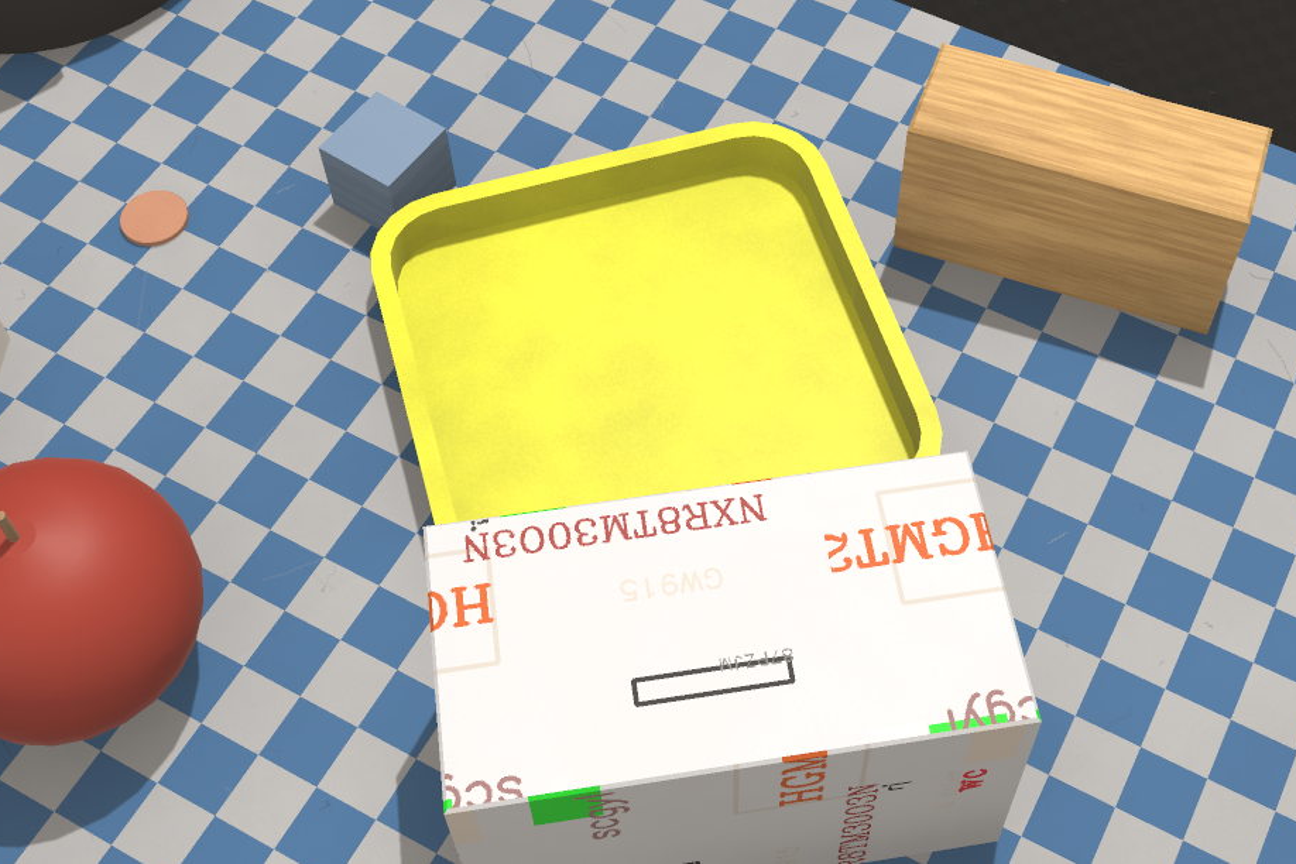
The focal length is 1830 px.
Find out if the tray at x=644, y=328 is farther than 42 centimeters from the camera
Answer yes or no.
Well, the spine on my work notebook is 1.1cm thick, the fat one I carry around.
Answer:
Yes
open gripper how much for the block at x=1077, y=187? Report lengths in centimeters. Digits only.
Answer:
6.2
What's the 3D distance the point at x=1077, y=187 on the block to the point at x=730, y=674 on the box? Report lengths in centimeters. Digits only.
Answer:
18.2
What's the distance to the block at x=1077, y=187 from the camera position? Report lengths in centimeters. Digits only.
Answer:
49.7
